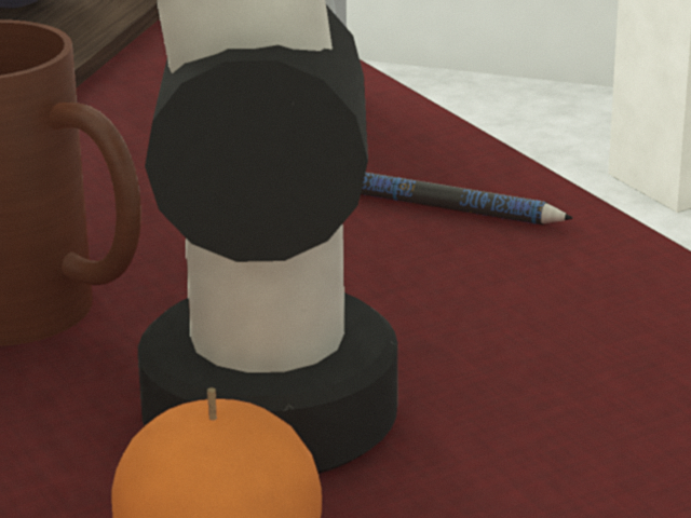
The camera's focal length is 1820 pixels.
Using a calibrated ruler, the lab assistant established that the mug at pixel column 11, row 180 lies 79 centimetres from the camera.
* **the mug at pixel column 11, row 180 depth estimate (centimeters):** 79
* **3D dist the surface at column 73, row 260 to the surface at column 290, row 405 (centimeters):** 16.5
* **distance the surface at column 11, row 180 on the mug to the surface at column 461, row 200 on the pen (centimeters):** 25.5
